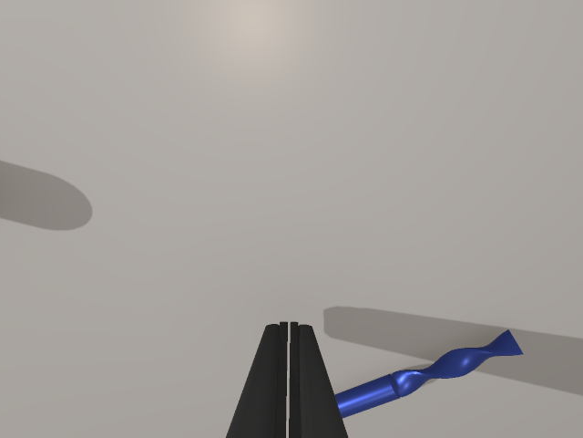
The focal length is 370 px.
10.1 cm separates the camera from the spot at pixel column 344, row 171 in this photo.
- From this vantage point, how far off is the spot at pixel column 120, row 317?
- 13.2 cm
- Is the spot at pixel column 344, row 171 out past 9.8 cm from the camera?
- yes
